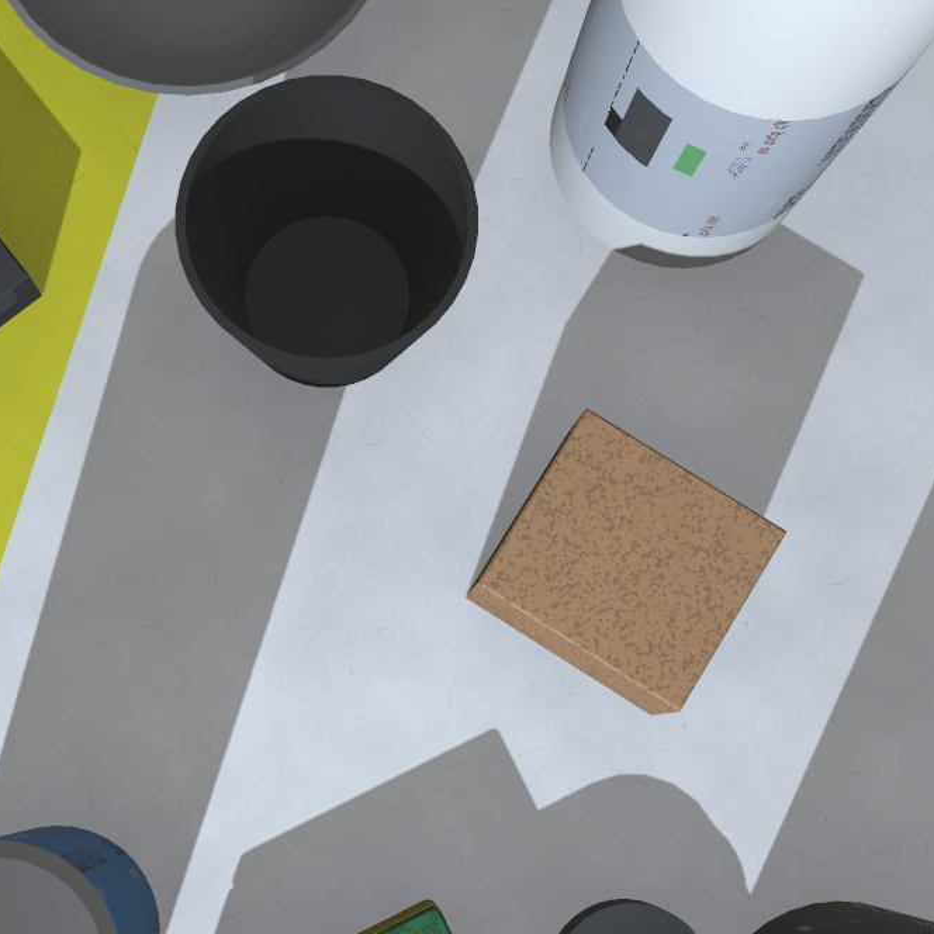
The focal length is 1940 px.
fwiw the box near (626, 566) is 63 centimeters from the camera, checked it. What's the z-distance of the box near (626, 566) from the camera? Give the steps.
Depth: about 63.0 cm (as stated)
So the depth is 63.0 cm.
